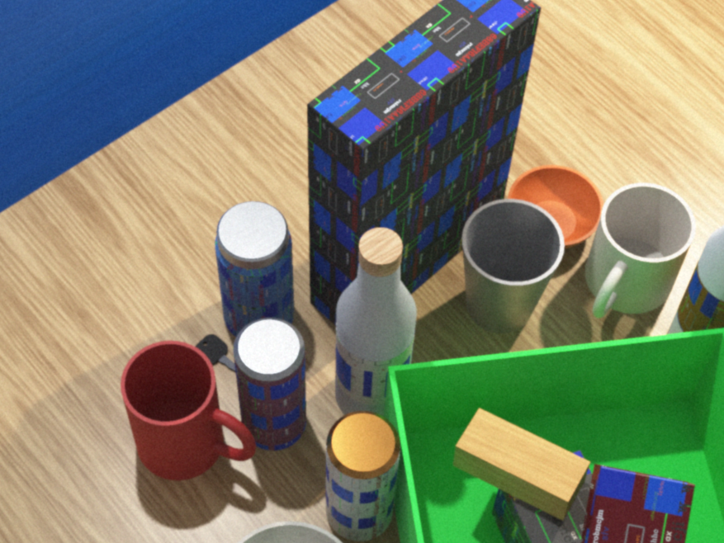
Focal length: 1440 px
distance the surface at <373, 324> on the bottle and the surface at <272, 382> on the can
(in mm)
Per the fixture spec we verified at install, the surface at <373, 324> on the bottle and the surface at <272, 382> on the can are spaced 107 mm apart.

I'll go with the given 107 mm.

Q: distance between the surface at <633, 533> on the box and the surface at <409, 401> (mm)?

I get 258 mm.

